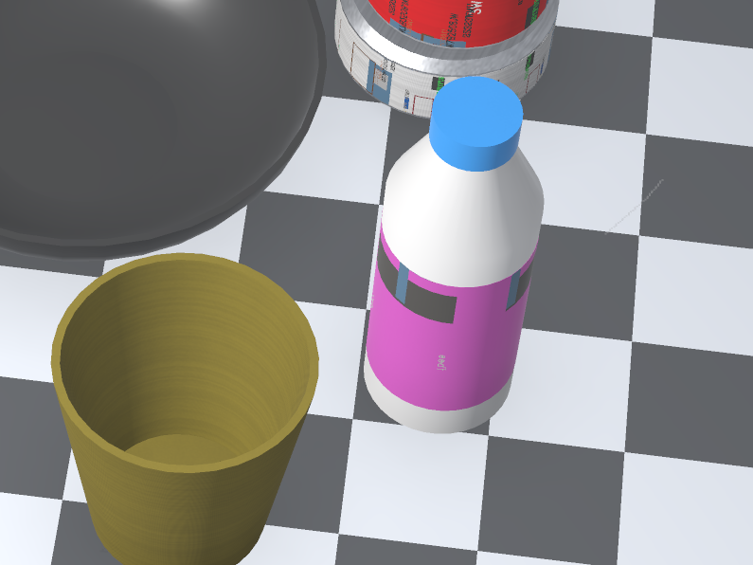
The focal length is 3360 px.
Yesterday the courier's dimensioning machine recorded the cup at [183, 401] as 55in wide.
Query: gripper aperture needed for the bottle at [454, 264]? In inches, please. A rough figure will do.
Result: Approximately 2in
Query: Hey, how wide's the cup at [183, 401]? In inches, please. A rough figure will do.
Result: That 55in doesn't fit this picture. I'd estimate 3in.
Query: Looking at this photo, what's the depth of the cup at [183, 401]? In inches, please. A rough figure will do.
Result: Approximately 47in
